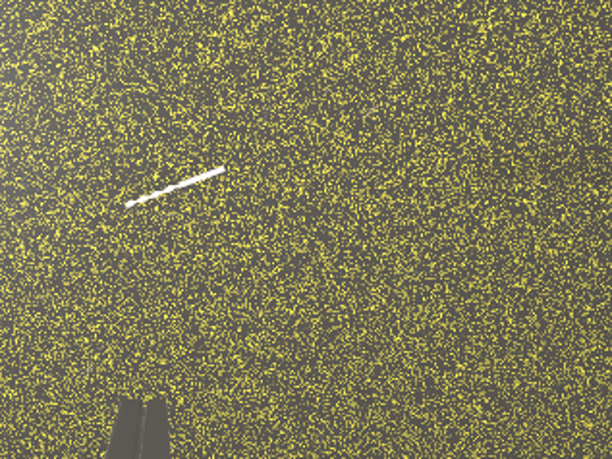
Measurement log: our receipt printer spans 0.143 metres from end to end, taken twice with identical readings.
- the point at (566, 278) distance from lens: 0.354 metres.
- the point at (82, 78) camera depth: 0.25 metres.
